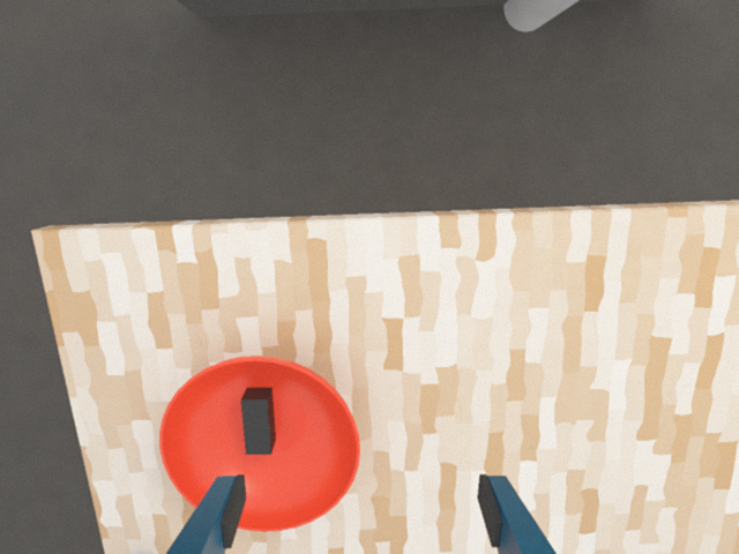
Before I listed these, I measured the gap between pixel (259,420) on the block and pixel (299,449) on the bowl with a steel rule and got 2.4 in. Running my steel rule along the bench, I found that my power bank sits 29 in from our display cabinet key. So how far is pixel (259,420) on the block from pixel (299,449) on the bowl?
2.4 in
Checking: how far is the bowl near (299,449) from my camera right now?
18.6 in
